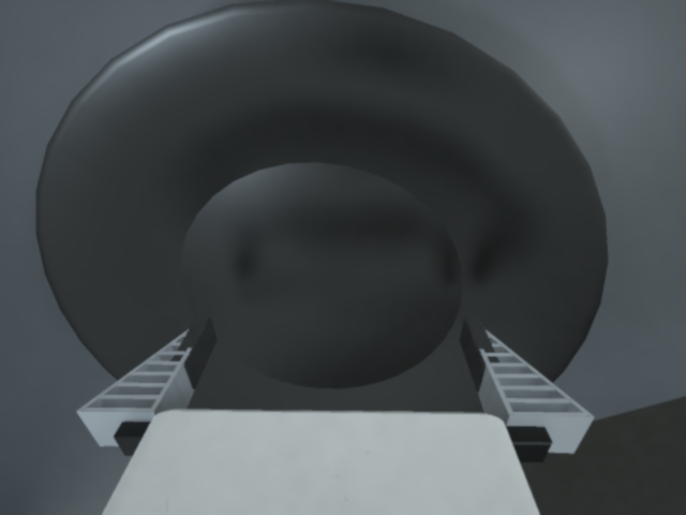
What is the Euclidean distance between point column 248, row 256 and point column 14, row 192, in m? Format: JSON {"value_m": 0.109}
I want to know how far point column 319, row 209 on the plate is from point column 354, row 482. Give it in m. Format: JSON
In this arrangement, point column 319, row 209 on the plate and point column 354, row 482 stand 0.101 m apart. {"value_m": 0.101}
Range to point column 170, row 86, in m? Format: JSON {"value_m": 0.115}
